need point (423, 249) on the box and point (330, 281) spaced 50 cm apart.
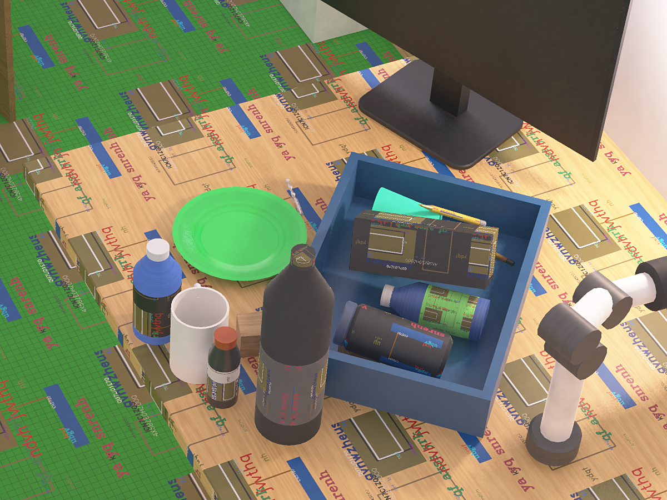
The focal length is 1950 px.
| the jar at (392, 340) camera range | 256 cm. |
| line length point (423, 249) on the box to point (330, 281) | 16 cm. |
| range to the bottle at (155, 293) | 257 cm. |
